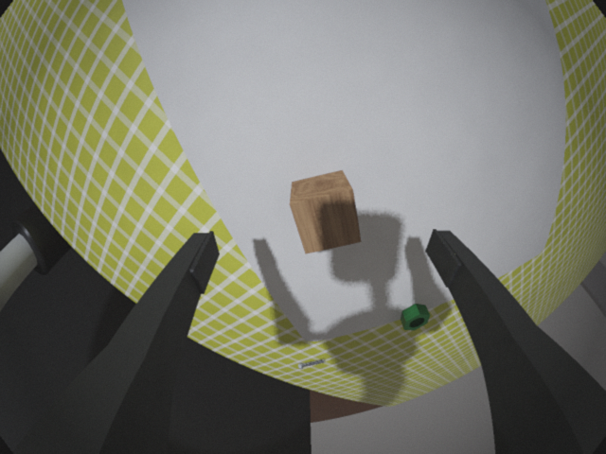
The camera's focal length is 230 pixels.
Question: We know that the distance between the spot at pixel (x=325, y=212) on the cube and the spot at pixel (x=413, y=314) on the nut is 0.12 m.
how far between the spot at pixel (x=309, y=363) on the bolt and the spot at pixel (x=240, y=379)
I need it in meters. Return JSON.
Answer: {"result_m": 0.325}

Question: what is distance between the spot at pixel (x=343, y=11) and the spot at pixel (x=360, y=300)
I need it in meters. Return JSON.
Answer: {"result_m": 0.164}

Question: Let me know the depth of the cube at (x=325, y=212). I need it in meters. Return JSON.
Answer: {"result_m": 0.086}

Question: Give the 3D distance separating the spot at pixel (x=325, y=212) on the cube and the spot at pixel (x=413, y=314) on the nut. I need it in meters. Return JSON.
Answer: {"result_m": 0.12}

